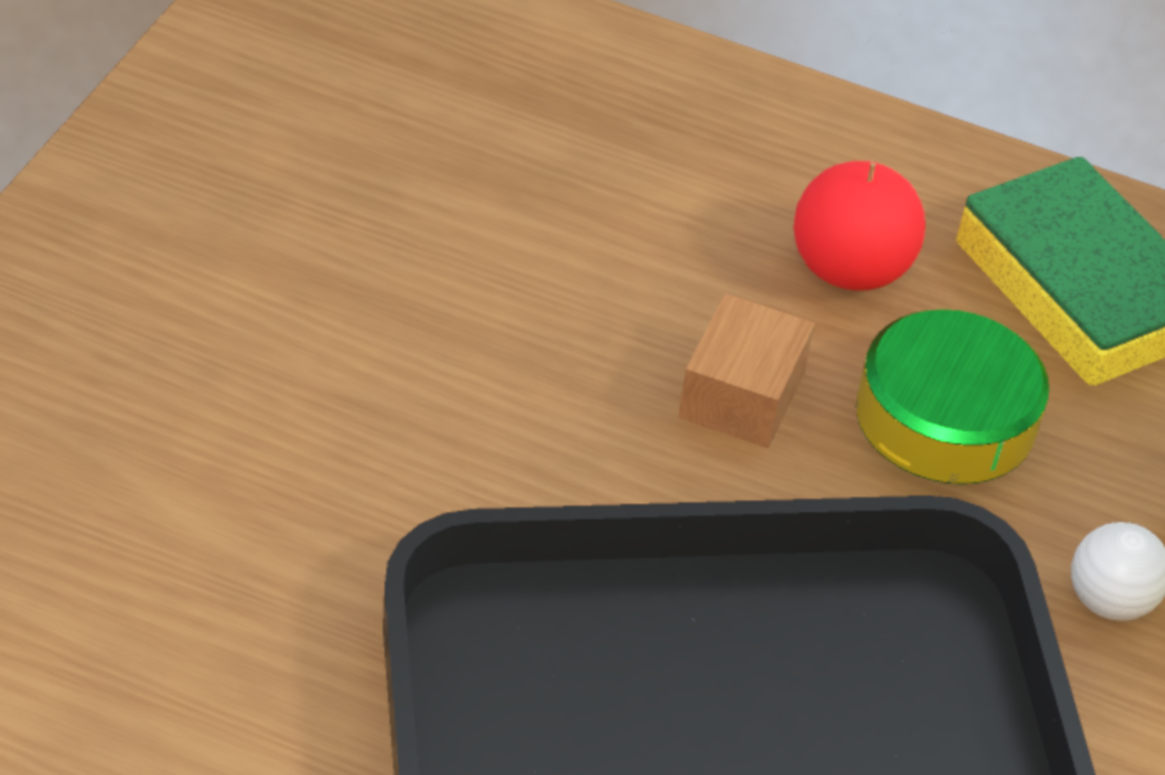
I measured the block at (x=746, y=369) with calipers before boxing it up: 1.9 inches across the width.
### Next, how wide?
1.9 inches.

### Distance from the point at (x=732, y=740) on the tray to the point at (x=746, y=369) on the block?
7.4 inches.

